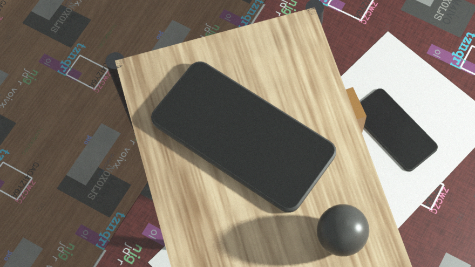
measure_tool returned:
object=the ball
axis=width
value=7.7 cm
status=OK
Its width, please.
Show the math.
True size ≈ 7.7 cm (given)
Answer: 7.7 cm
